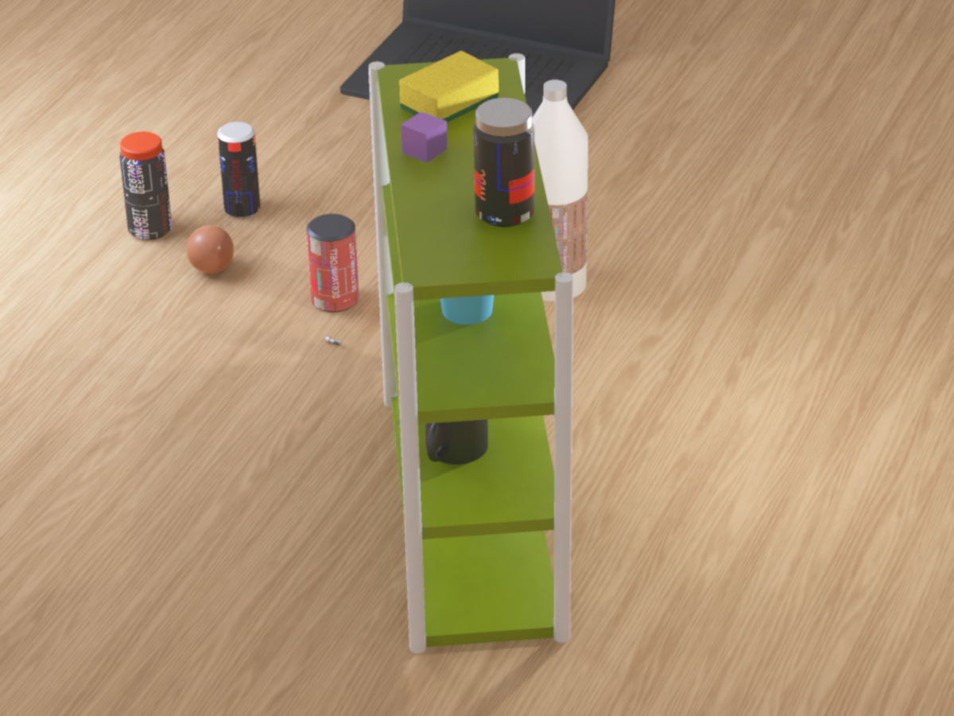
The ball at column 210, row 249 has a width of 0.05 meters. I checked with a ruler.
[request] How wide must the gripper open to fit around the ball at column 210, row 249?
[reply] 0.05 meters.
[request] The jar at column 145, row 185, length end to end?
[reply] 0.12 meters.
